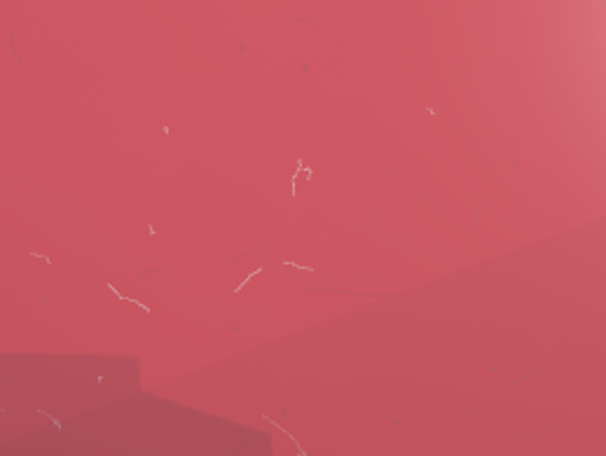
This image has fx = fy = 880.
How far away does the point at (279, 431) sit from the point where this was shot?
177 mm.

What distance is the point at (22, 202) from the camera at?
159 mm.

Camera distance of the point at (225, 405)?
175 mm.

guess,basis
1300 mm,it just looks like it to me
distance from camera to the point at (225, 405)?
175 mm.

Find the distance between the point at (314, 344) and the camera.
169 mm.

